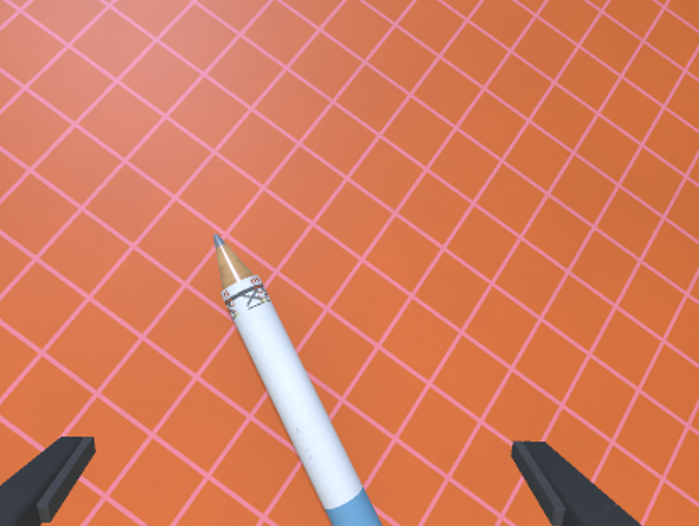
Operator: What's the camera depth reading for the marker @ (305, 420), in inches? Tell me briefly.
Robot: Roughly 5.9 inches from the viewpoint.
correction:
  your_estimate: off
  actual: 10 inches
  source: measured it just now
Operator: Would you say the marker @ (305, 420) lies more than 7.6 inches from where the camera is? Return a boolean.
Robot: true
